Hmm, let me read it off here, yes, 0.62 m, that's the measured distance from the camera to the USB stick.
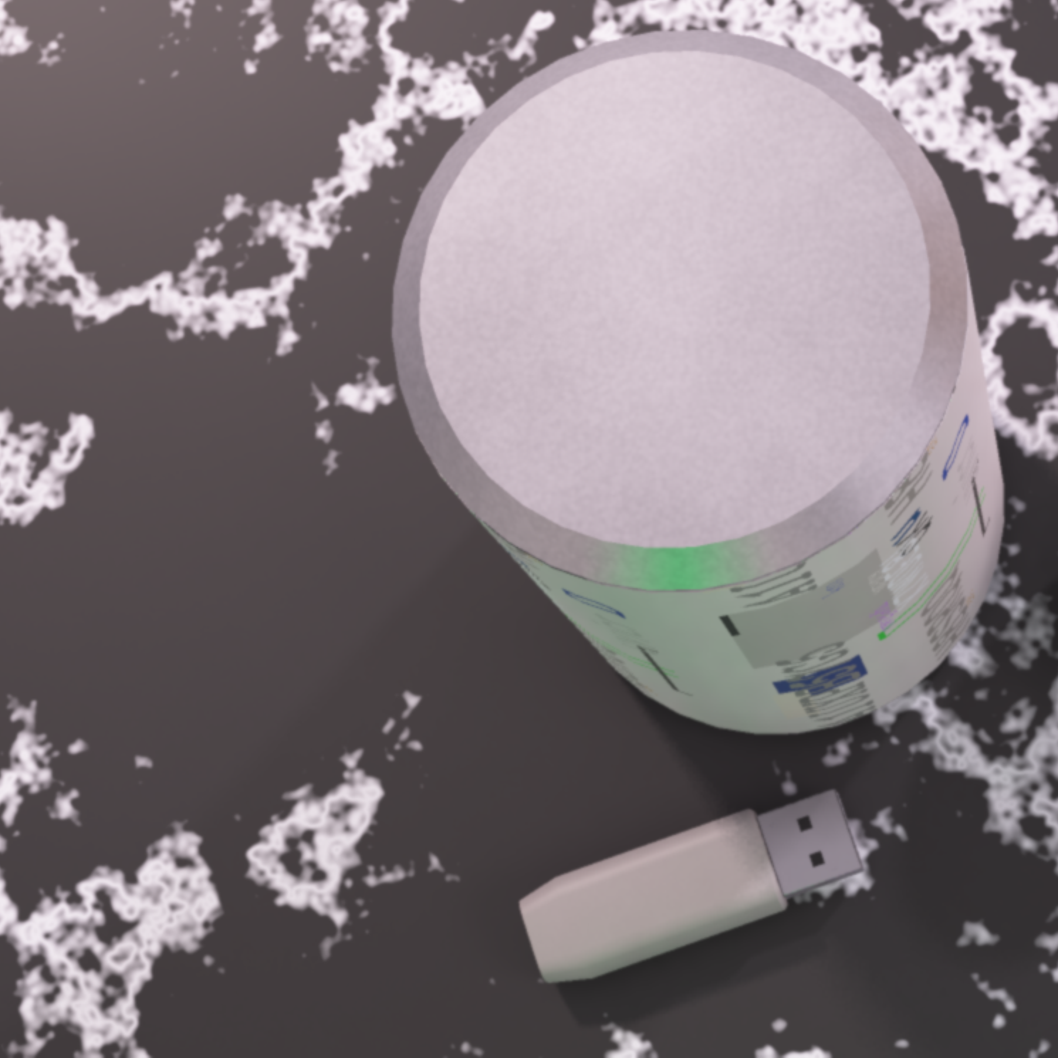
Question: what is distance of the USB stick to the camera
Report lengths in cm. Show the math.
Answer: Depth = 62.0 cm, as given
There's nothing to calculate: the depth is 62.0 cm.
